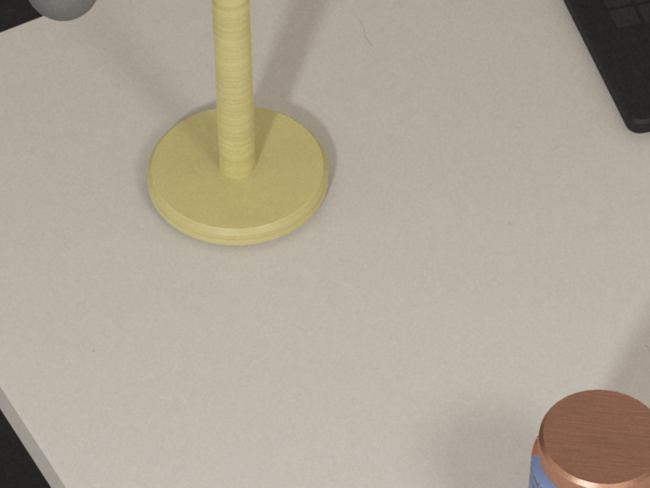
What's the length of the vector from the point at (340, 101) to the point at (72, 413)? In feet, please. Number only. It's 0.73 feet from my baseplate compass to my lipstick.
0.9

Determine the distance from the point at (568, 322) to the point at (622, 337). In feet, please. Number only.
0.1

